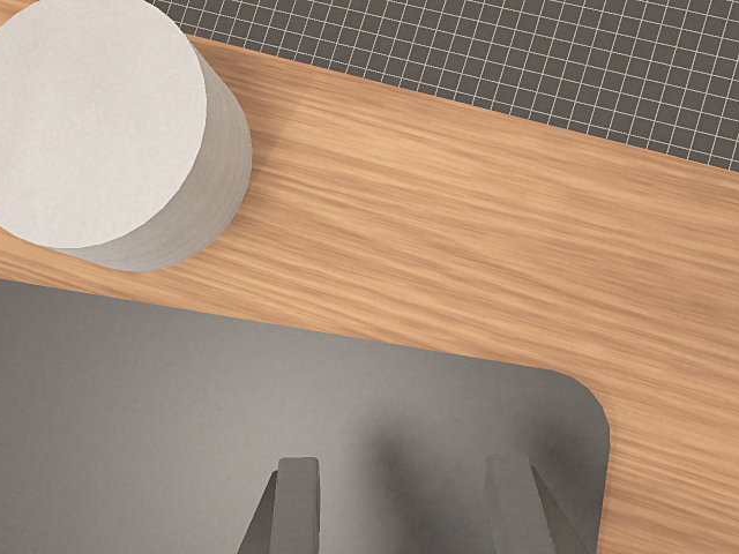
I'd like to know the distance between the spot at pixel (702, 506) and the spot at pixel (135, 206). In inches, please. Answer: Measured in 3D, the distance from the spot at pixel (702, 506) to the spot at pixel (135, 206) is 5 inches.
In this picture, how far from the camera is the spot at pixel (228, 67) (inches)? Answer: The spot at pixel (228, 67) is at a depth of 7 inches.
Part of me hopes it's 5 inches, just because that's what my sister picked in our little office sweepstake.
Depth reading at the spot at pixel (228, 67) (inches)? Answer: Seen from the camera, the spot at pixel (228, 67) lies at a depth of 7 inches.
